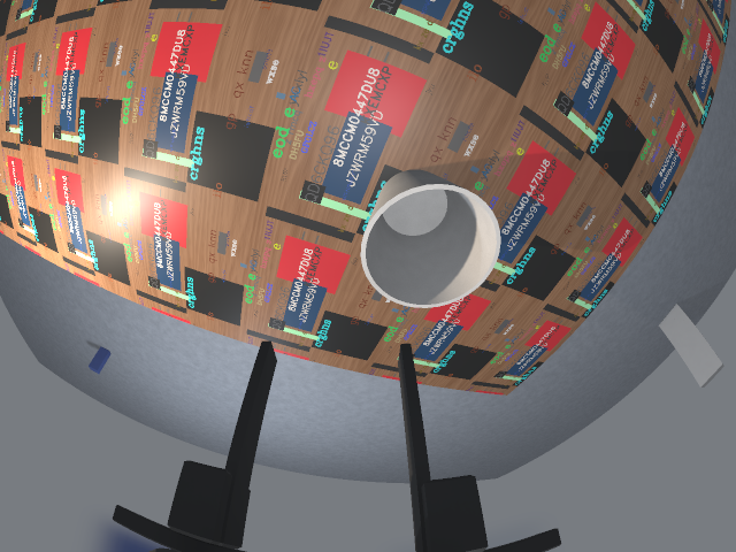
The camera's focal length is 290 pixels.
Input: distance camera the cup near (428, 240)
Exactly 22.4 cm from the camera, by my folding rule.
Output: 22.4 cm
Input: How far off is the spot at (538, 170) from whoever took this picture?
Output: 19.9 cm
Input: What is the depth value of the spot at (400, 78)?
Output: 16.3 cm
